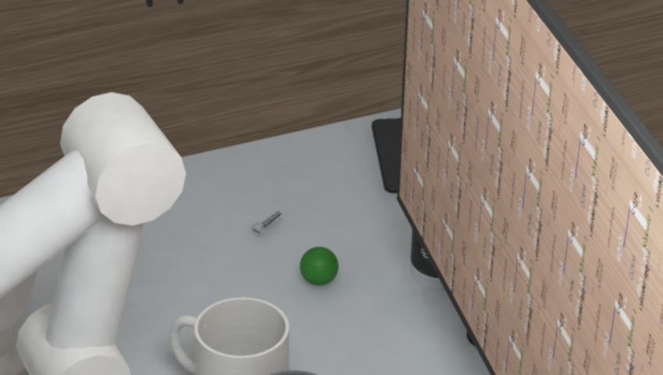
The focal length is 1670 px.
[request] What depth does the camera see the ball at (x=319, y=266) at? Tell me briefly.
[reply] Looks like 168.7 cm.
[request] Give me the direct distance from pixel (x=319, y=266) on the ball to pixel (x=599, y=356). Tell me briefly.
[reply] ~54.8 cm
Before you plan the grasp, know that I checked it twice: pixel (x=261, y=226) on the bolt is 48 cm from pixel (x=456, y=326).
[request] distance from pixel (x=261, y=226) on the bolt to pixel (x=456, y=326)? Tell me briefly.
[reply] 48 cm, as you mentioned.
